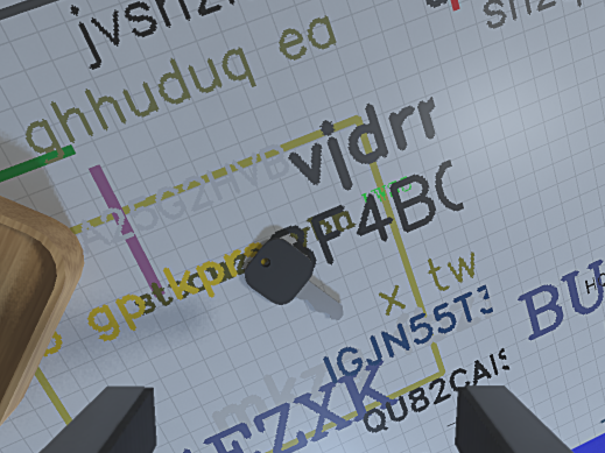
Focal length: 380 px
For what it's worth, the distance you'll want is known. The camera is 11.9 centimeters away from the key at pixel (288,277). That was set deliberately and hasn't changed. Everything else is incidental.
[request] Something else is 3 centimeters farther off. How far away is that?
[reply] It works out to 14.9 centimeters.
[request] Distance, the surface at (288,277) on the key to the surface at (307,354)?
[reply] 2.9 centimeters
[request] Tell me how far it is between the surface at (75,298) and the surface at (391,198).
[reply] It comes to 10.1 centimeters.
